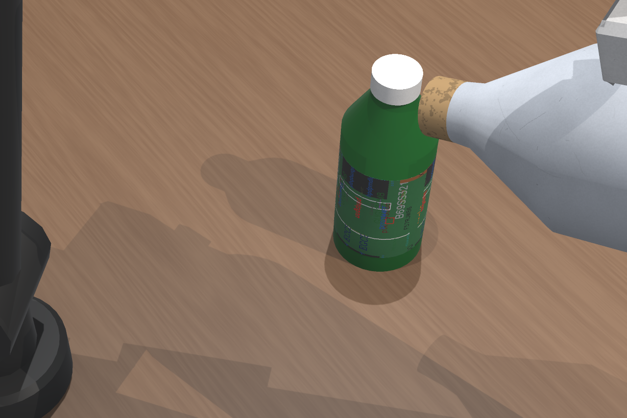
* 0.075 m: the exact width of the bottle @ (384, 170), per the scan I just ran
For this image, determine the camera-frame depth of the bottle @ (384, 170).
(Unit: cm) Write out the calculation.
Actual span ≈ 7.5 cm, as given
Opposite edges: (338, 158), (434, 166)
Span in pixels = √((434 − 338)² + (166 − 158)²) = 96 px
Focal length ≈ 1170 px
Depth = focal length × actual span ÷ span in pixels = 1170 × 7.5 ÷ 96 = 91.4 cm
